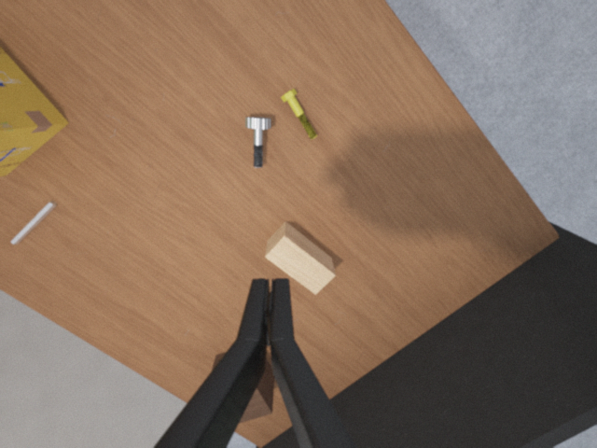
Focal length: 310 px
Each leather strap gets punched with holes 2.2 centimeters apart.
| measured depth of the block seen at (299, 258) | 31.2 centimeters |
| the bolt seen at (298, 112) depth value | 28.7 centimeters |
